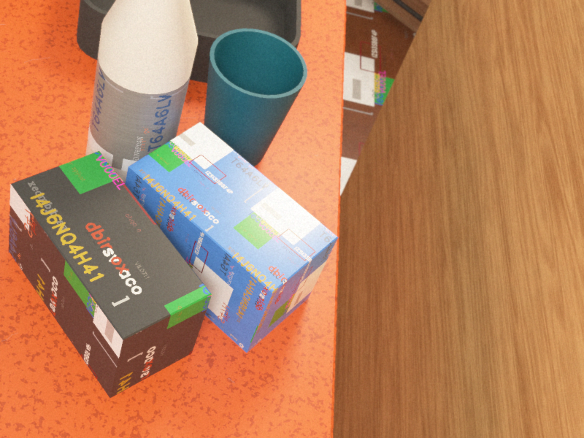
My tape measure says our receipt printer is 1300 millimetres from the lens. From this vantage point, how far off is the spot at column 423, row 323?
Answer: 796 millimetres
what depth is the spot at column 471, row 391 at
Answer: 661 millimetres
